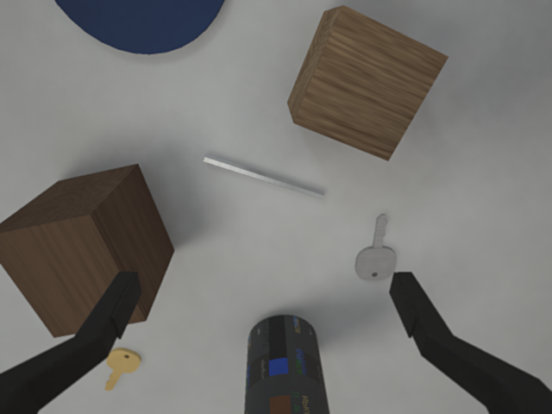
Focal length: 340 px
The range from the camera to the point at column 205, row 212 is 21.6 cm.
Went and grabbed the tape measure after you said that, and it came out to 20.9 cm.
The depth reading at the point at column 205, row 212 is 20.9 cm.
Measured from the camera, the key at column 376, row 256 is 22.4 cm away.
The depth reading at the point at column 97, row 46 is 16.6 cm.
